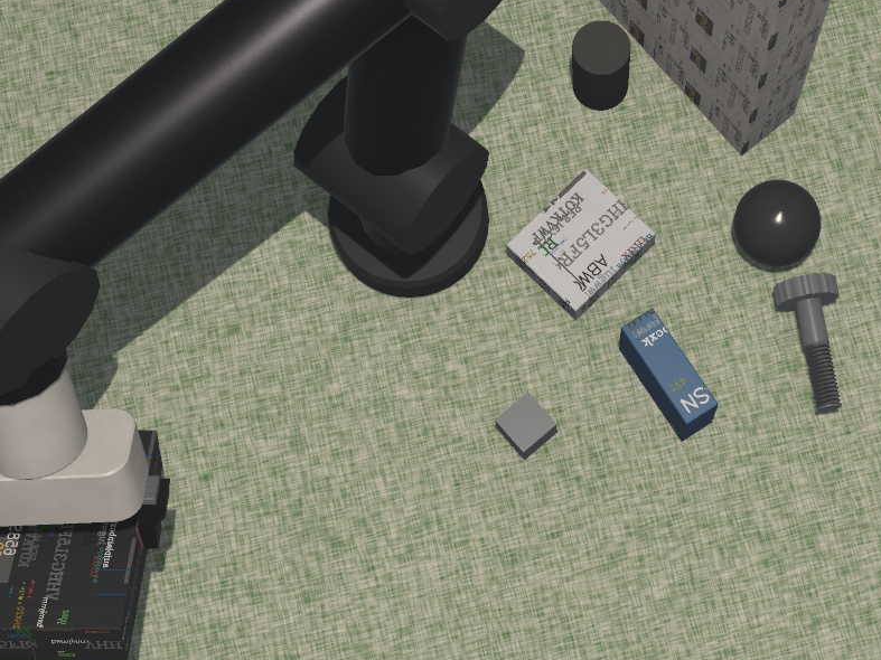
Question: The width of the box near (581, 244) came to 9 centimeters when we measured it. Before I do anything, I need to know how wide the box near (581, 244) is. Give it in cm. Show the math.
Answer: Physical size ≈ 9.0 cm (as stated)
There's nothing to calculate: the width is 9.0 cm.
